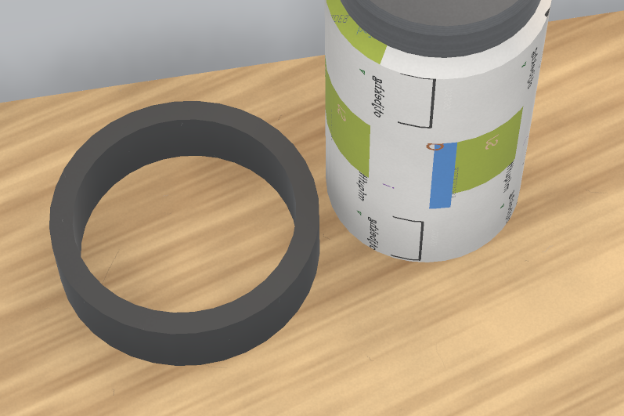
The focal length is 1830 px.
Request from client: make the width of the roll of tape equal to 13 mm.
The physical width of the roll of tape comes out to 91 mm.
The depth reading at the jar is 539 mm.
